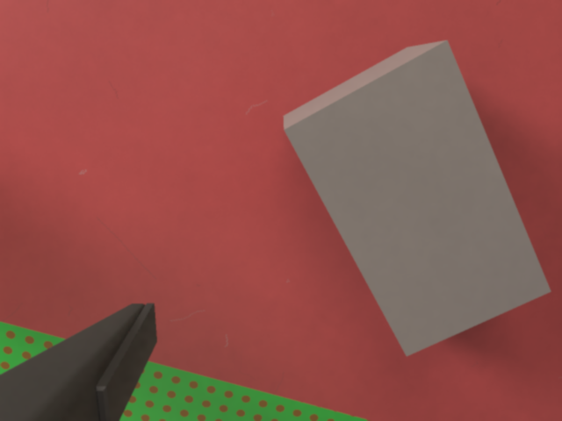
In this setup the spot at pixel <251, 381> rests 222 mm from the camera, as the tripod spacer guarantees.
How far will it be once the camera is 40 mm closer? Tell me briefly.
It works out to 182 mm.
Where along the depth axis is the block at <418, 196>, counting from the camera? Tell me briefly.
The camera is 148 mm from the block at <418, 196>.
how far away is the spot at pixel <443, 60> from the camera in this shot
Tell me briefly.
The depth is 136 mm.
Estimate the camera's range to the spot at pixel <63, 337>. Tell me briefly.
That's 215 mm.
